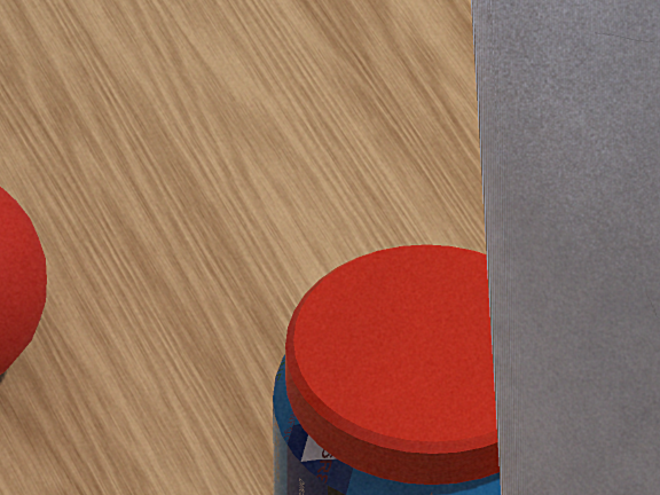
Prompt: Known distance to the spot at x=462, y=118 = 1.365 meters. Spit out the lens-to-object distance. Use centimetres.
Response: 136.5 cm.

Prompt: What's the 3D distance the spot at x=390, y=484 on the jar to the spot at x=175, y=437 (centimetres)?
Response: 23 cm.

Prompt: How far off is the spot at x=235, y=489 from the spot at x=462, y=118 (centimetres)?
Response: 19.3 cm.

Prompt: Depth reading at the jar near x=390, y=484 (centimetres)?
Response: 103.5 cm.

